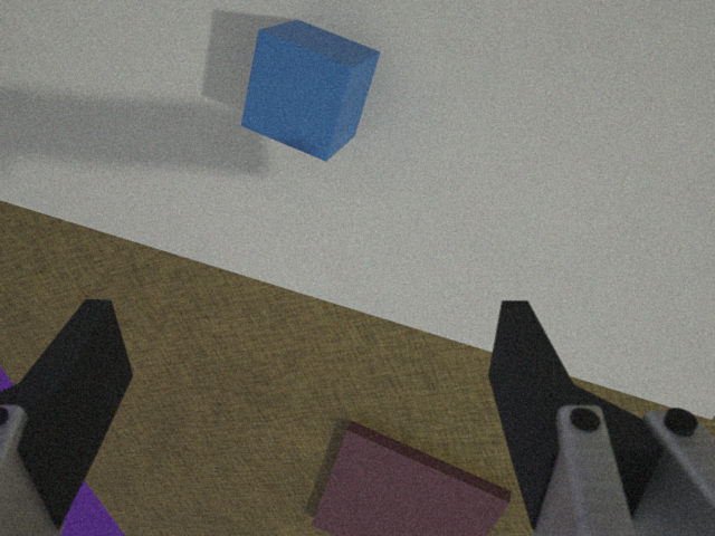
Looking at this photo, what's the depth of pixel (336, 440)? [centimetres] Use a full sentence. The camera depth at pixel (336, 440) is 31.8 centimeters.
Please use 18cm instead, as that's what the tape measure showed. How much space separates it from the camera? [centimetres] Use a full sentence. Seen from the camera, pixel (336, 440) lies at a depth of 18 centimeters.
